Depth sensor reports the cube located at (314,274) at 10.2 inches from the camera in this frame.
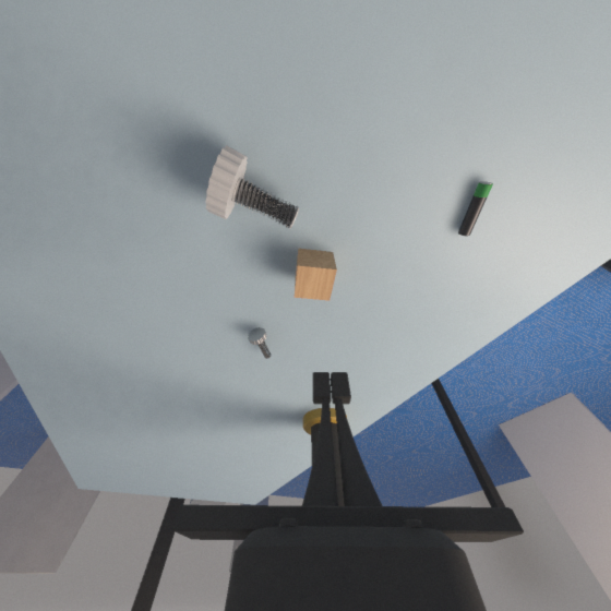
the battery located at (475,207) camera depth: 9.7 inches
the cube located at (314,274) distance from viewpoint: 10.2 inches
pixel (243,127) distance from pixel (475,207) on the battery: 9.8 inches
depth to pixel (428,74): 7.5 inches
